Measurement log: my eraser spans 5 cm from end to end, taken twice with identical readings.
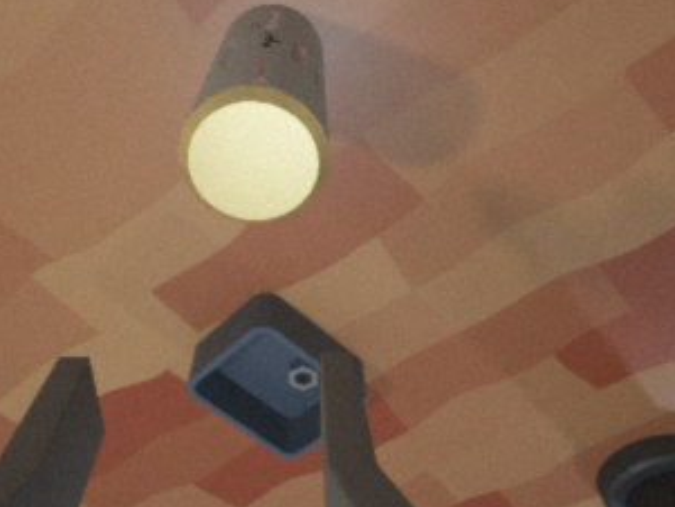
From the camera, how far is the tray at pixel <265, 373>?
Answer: 45 cm
